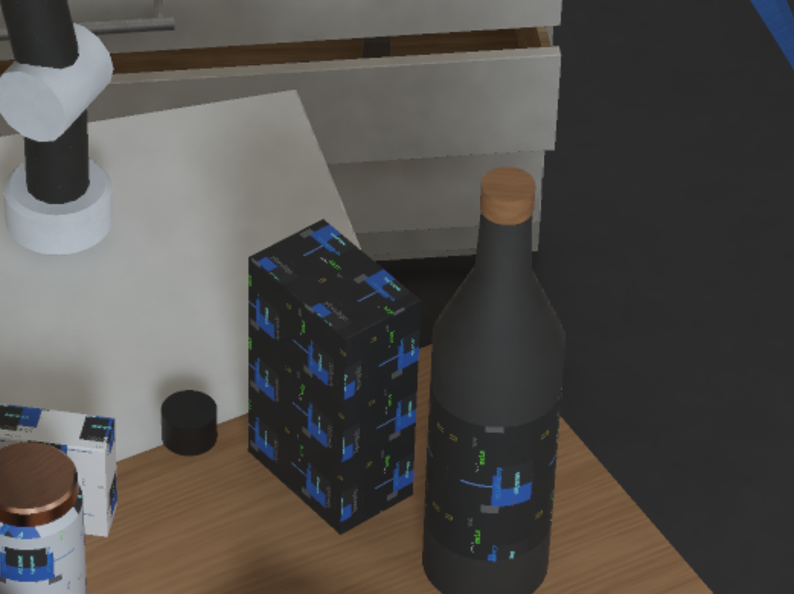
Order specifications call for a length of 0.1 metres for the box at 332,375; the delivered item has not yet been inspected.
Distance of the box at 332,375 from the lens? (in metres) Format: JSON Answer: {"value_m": 2.35}
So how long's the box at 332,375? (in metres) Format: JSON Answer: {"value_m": 0.19}
